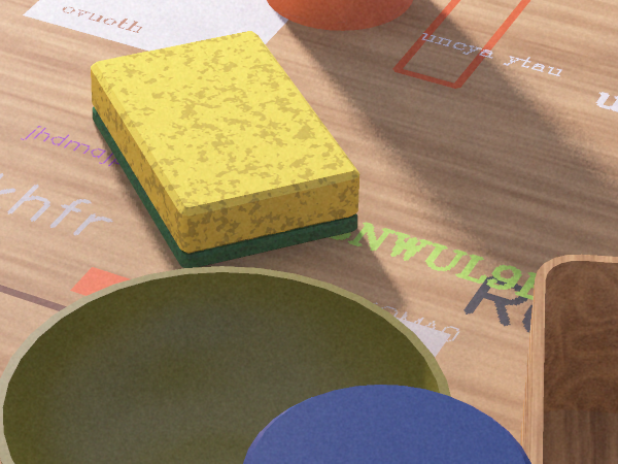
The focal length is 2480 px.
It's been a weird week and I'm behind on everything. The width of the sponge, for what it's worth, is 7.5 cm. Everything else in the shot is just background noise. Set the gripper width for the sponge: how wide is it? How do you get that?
Physical size ≈ 7.5 cm (as stated)
No estimate is needed, so the answer is 7.5 cm.
